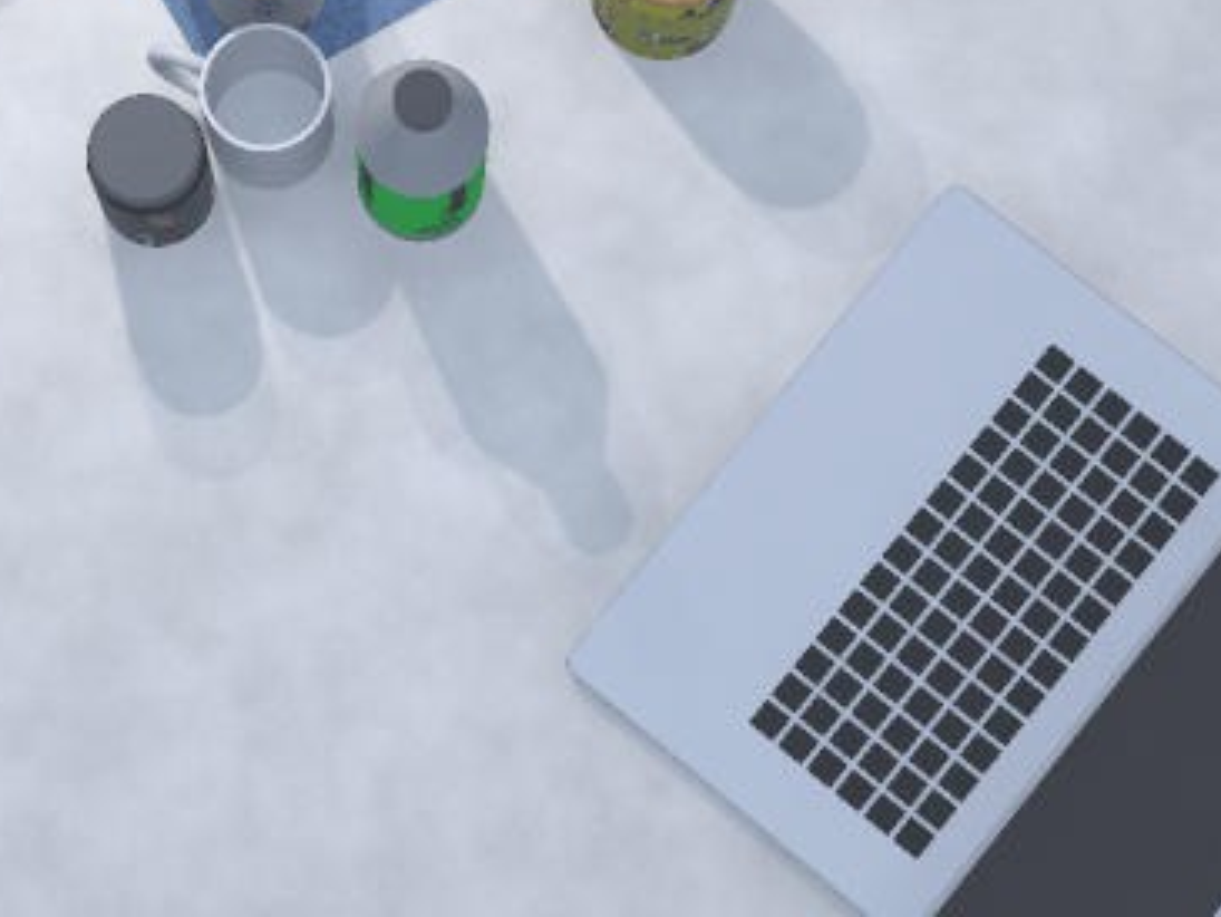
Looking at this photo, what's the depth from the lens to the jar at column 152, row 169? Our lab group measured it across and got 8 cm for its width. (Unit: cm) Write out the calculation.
True span ≈ 8.0 cm (from the question)
Edge pixels: (94, 188), (205, 151)
Span in the image = √((205 - 94)² + (188 - 151)²) = 117 px
Focal length ≈ 3670 px
Distance from the camera = focal length · true span / span in the image = 3670 · 8.0 / 117 = 250.9 cm
